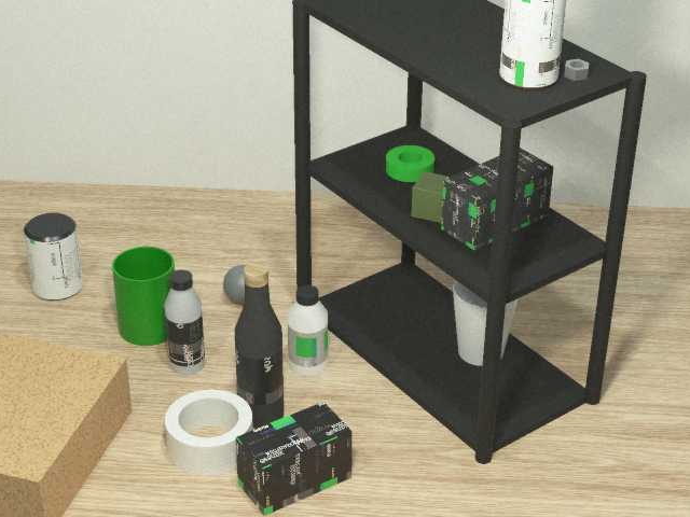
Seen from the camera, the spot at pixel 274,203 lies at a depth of 7.4 feet.
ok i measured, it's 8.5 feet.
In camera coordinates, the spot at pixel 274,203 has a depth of 8.5 feet.
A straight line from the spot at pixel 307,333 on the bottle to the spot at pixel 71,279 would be 1.5 feet long.
